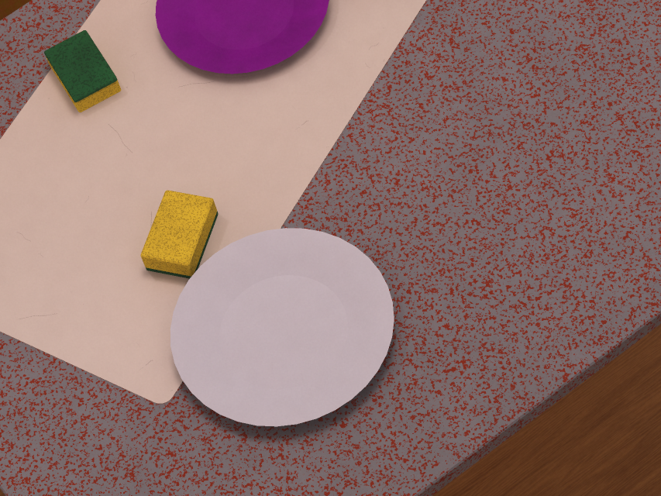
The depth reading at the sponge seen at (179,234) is 2.57 m.
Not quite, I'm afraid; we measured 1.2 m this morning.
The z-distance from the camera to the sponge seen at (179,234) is 1.2 m.
